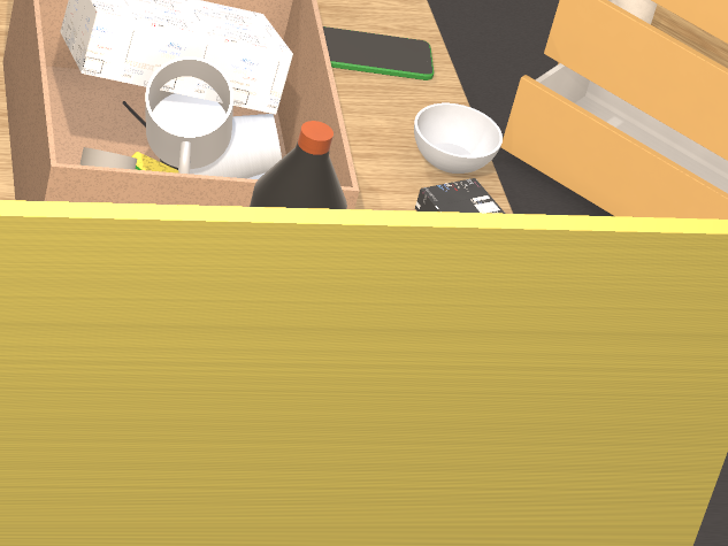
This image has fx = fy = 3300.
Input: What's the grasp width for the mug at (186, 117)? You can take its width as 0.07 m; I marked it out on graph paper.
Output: 0.07 m.
